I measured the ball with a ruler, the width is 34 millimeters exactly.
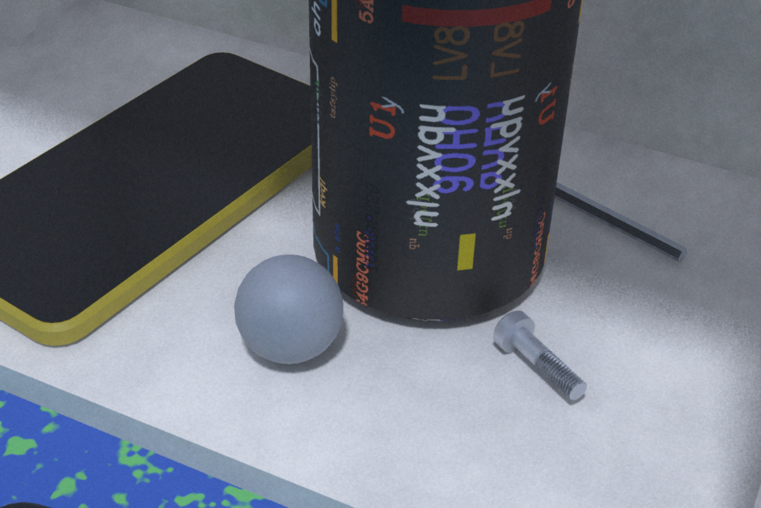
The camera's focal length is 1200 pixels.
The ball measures 34 millimeters across.
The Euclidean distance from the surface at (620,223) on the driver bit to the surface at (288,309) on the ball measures 143 millimeters.
